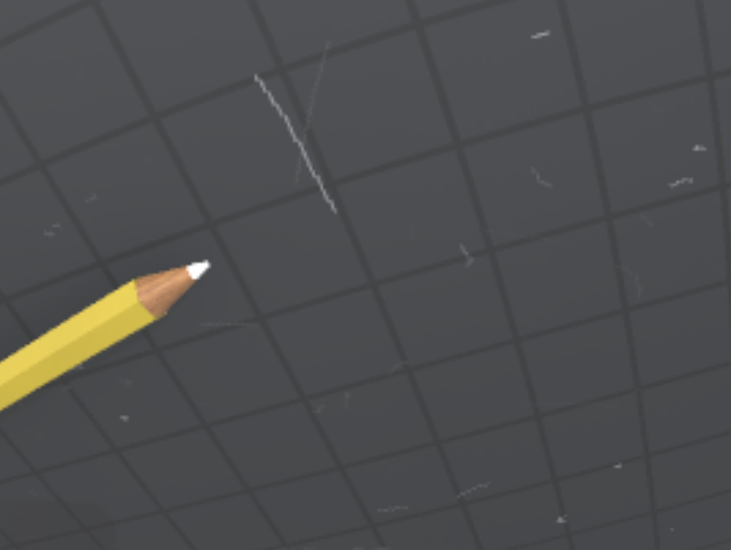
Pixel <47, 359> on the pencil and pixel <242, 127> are 64 mm apart.
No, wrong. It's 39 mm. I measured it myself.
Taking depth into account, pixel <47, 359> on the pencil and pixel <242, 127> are 39 mm apart.
